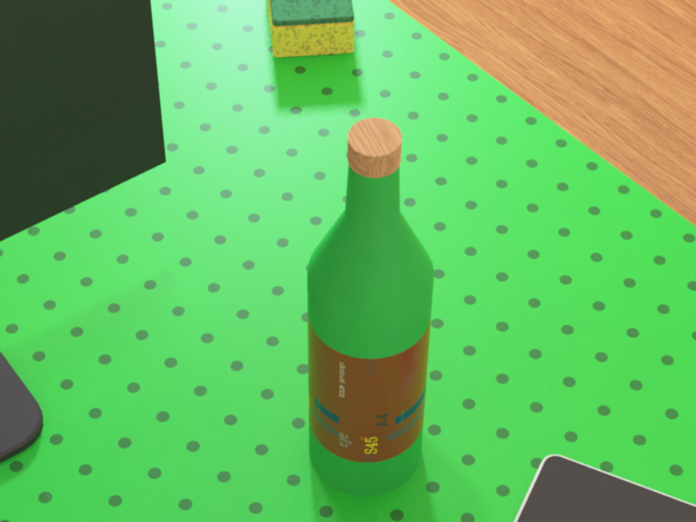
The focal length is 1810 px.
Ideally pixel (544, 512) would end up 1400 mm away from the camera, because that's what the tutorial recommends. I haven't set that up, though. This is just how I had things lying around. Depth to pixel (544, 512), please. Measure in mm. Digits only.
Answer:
1182
